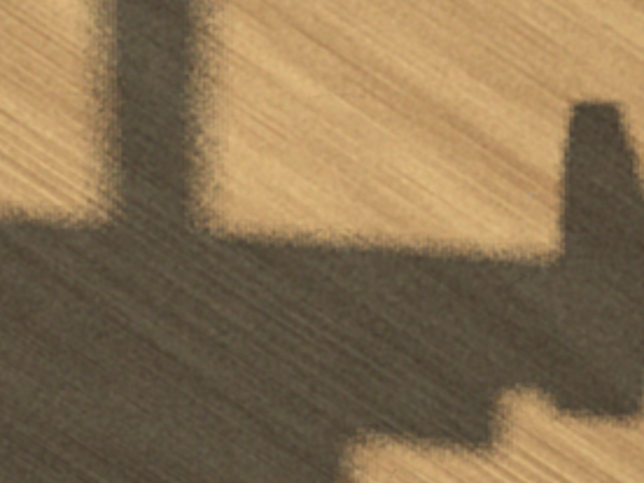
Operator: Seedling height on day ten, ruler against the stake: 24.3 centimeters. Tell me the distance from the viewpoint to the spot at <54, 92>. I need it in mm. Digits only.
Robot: 168
